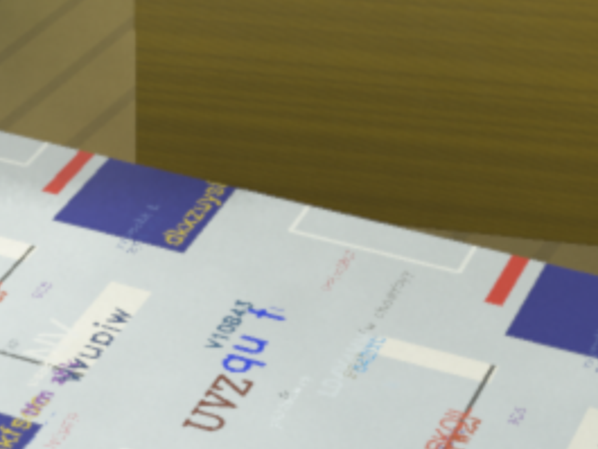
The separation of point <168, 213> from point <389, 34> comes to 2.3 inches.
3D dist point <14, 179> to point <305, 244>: 2.2 inches
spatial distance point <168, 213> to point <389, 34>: 2.3 inches
